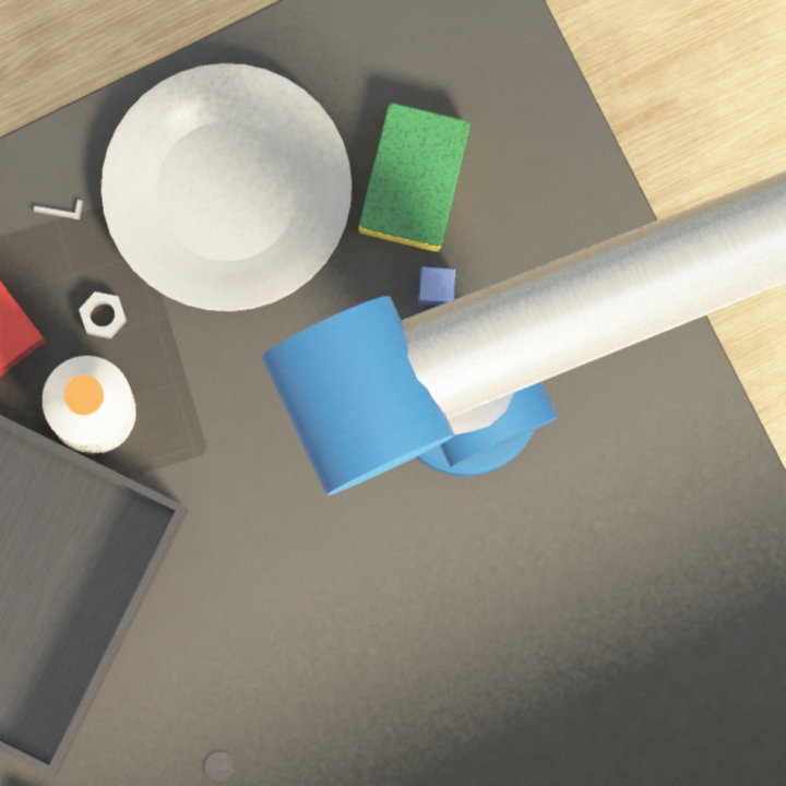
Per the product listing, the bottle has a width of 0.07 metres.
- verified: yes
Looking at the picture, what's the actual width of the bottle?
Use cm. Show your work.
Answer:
Real span = 7.0 cm (from the question)
No estimate is needed, so the answer is 7.0 cm.
